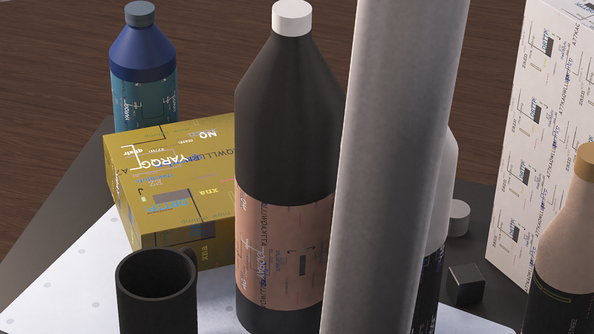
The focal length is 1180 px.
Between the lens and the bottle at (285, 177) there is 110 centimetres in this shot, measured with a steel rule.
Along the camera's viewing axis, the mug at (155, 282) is 118.9 centimetres out.
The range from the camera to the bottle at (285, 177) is 110 centimetres.
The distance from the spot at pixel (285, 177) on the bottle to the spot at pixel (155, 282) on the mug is 19.1 centimetres.
